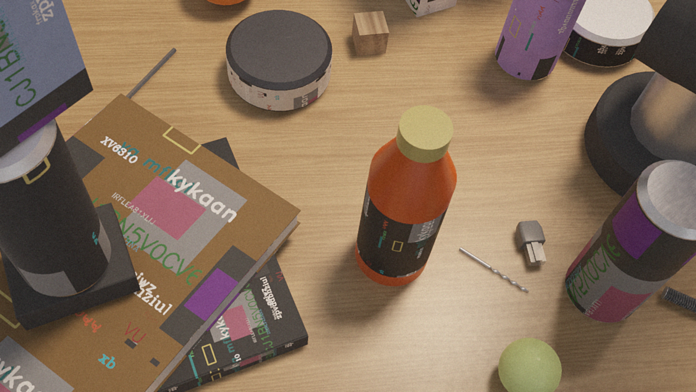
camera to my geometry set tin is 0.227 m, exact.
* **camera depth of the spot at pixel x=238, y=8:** 0.643 m
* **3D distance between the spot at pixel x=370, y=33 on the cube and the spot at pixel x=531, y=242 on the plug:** 0.218 m
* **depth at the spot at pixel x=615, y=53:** 0.618 m
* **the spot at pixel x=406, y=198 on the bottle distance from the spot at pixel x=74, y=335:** 0.219 m
